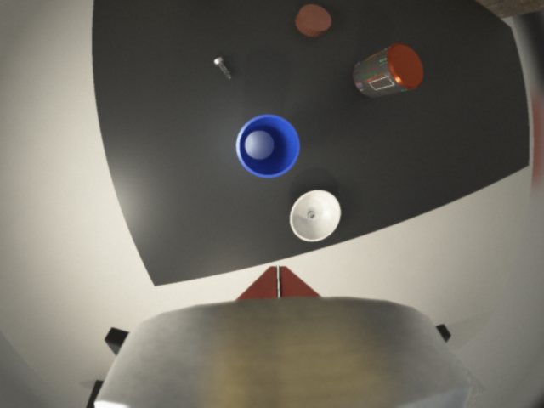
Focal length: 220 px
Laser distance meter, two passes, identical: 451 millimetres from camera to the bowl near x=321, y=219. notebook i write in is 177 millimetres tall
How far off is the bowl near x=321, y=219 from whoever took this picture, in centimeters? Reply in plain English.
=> The distance from the camera to the bowl near x=321, y=219 is 45.1 centimetres.
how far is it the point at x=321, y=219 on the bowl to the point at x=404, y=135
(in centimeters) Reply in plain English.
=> The Euclidean distance from the point at x=321, y=219 on the bowl to the point at x=404, y=135 measures 27.9 centimetres.
